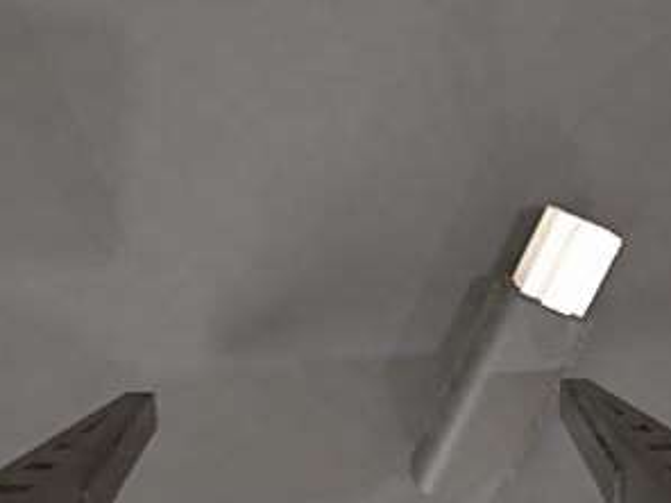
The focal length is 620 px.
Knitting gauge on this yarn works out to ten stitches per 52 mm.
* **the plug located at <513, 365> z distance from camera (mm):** 106
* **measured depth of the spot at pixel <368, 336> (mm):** 119
